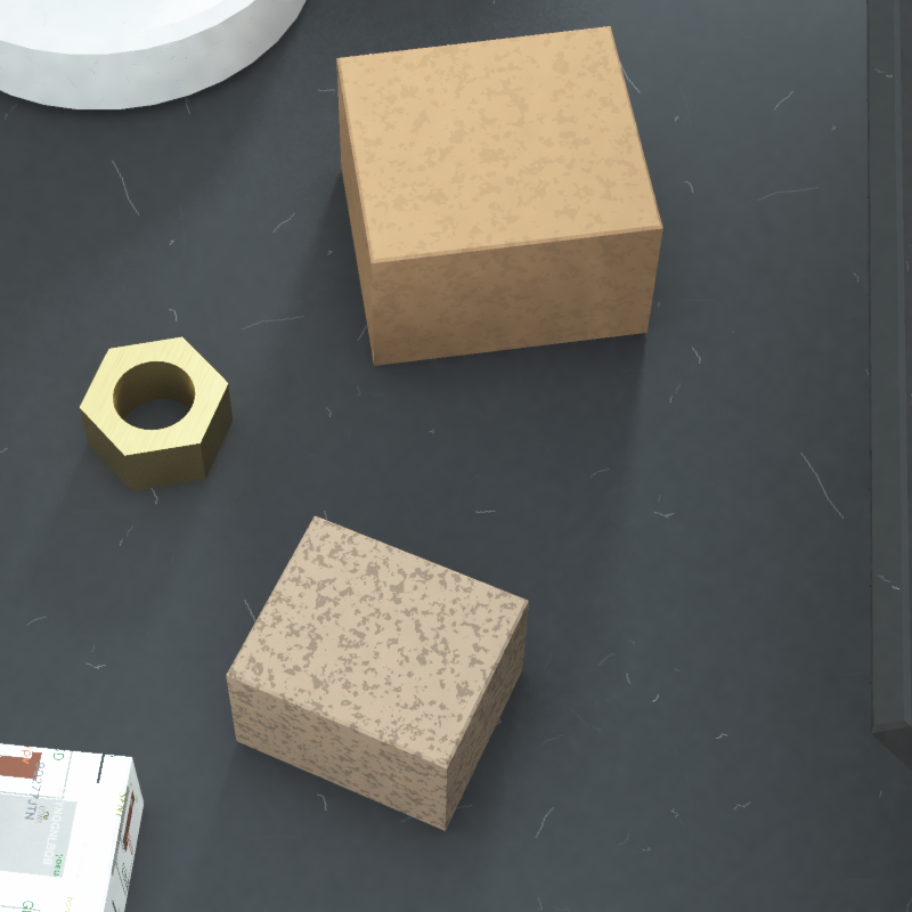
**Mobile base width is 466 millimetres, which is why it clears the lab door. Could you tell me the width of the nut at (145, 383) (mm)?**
44 millimetres.

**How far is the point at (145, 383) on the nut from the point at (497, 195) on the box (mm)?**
120 millimetres.

